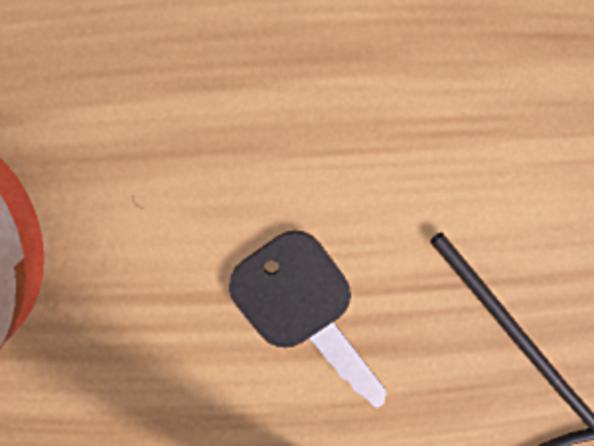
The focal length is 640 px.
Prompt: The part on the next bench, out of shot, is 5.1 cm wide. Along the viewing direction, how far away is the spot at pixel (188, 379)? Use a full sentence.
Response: In camera coordinates, the spot at pixel (188, 379) has a depth of 17.4 cm.

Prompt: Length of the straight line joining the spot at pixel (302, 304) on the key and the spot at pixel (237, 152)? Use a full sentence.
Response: The straight-line distance between the spot at pixel (302, 304) on the key and the spot at pixel (237, 152) is 4.3 cm.

